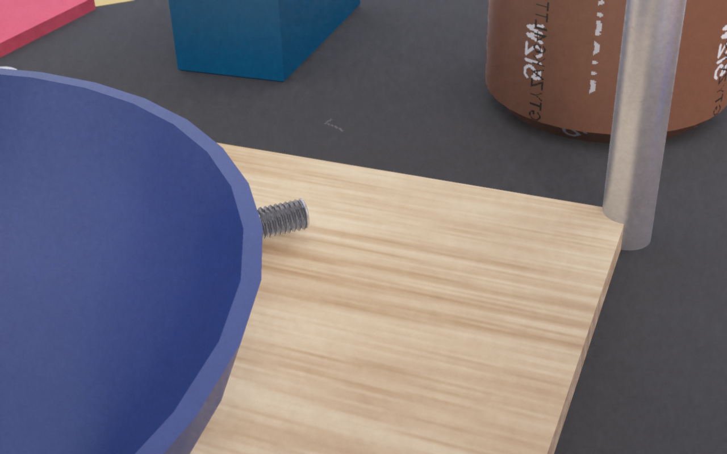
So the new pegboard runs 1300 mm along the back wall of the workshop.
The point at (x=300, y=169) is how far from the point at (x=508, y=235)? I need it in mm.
about 65 mm
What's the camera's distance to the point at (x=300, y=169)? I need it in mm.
about 276 mm
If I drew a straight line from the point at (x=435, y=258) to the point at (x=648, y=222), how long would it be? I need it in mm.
about 56 mm
